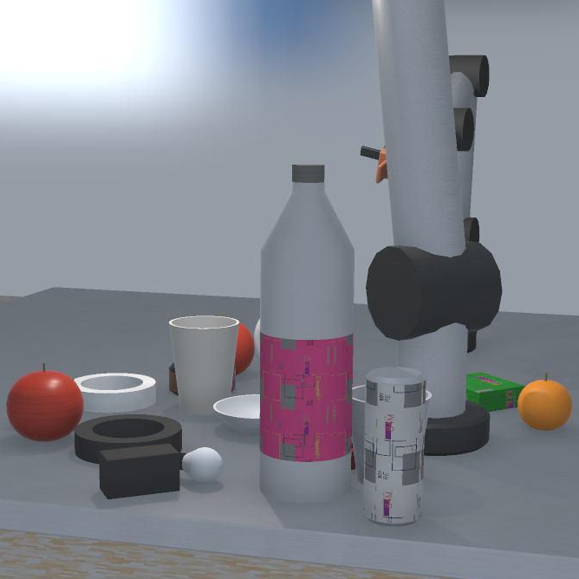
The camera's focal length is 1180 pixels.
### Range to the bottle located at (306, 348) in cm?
106.8 centimetres.

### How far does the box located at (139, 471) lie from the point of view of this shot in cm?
110.7 centimetres.

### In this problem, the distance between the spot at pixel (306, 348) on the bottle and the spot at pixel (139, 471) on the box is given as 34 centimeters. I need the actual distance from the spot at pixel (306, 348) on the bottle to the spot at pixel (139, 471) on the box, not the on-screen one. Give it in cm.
34 centimetres.

